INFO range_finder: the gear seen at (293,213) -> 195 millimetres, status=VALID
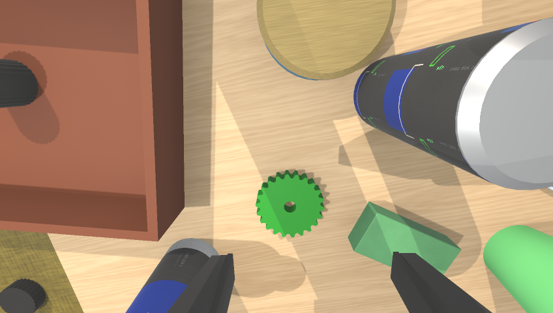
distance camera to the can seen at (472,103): 71 millimetres
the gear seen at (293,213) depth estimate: 195 millimetres
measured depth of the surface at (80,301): 230 millimetres
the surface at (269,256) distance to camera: 216 millimetres
